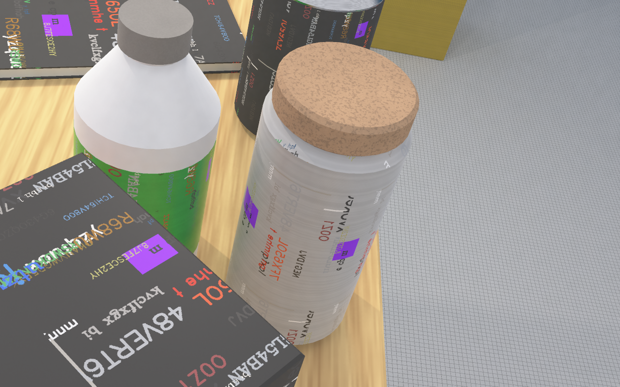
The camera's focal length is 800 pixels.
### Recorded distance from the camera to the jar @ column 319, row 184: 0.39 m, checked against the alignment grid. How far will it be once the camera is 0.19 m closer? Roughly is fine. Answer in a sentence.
It works out to 0.2 m.

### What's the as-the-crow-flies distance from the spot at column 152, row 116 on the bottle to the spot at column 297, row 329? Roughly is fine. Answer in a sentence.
I get 0.15 m.

